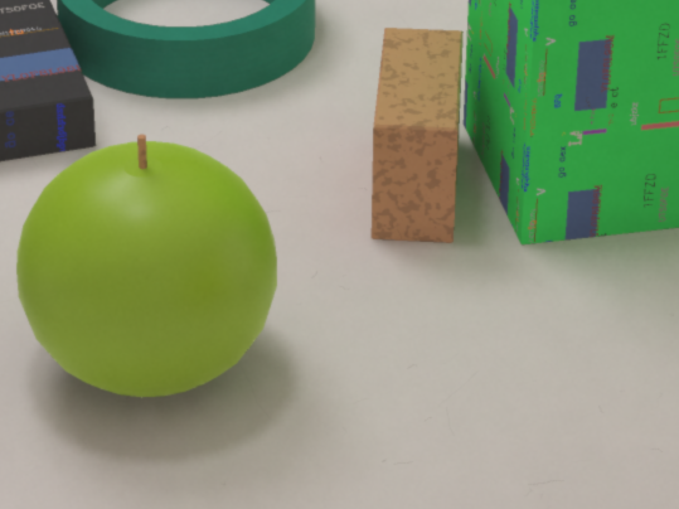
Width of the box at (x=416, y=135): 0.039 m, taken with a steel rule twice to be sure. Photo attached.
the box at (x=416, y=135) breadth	0.039 m
